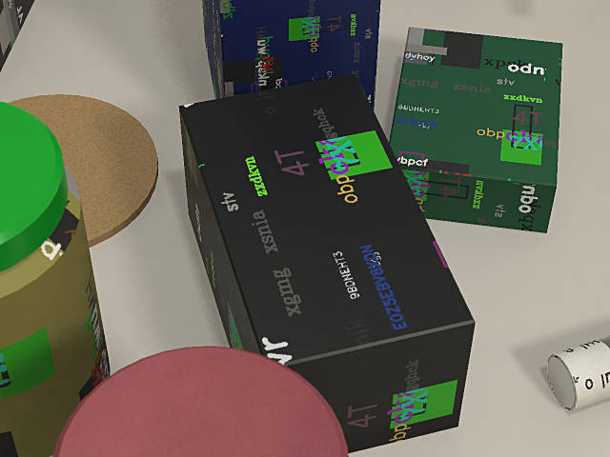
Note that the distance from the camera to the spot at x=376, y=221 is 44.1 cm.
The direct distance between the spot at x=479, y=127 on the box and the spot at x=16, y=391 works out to 21.9 cm.
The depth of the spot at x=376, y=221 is 44.1 cm.
